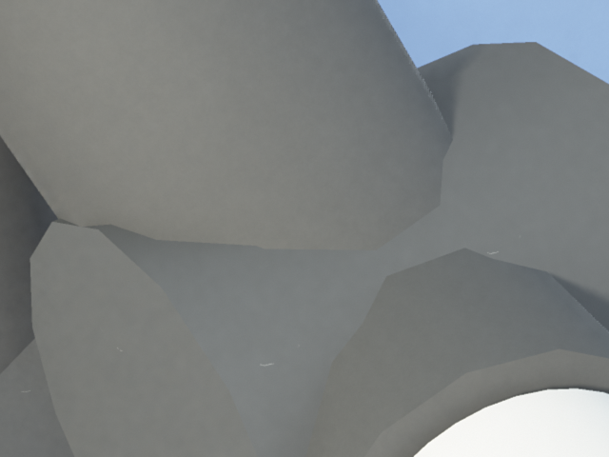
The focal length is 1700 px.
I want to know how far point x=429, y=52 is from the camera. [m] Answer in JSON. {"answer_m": 2.679}
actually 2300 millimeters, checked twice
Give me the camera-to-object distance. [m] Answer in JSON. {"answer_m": 2.3}
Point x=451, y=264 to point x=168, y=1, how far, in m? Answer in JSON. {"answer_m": 0.062}
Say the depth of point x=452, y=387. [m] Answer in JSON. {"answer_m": 0.247}
